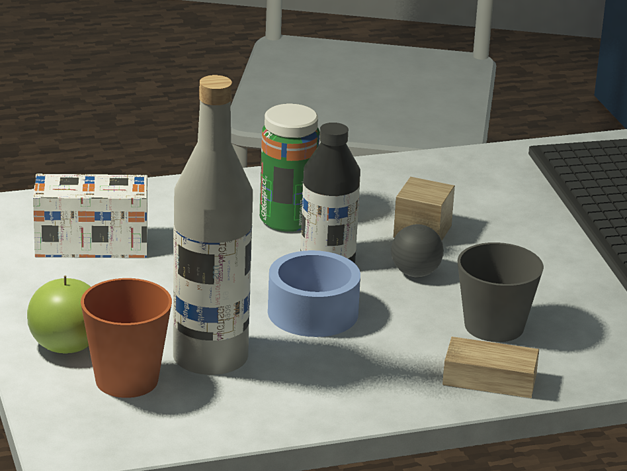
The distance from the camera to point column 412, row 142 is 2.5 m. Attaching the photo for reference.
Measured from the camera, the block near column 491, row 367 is 1.48 m away.
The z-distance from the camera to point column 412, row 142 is 2.5 m.
